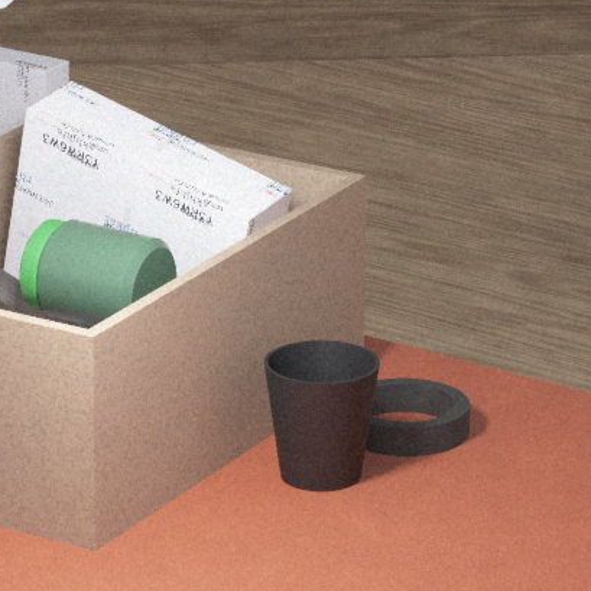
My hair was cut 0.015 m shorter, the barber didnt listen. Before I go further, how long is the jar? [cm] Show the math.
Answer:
Distance ≈ 343.4 cm
Edge pixels: (21, 258), (155, 289)
Size in pixels = √((155 - 21)² + (289 - 258)²) = 138 px
Focal length ≈ 4580 px
Actual size = distance × size in pixels / focal length = 343.4 × 138 / 4580 = 10.3 cm
